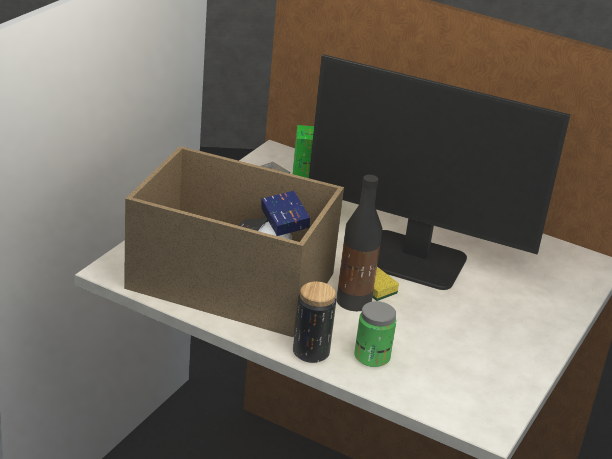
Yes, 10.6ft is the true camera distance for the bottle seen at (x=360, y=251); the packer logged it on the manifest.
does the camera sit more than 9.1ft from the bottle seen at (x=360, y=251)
Yes
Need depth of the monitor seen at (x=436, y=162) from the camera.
About 11.2ft
